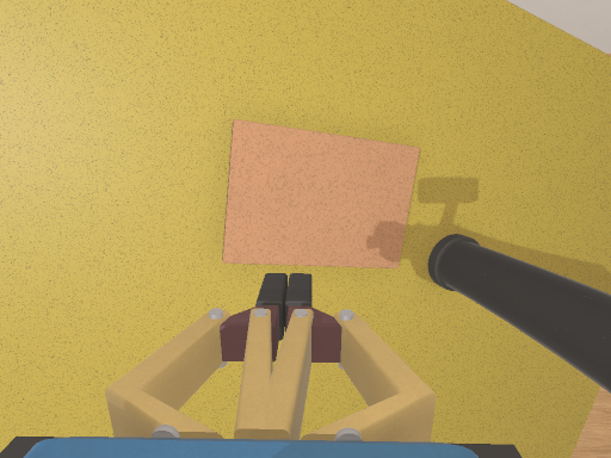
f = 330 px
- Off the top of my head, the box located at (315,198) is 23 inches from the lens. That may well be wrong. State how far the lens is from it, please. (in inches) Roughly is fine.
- 17 inches
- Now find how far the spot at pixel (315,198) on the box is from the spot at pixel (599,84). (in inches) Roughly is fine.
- 20 inches
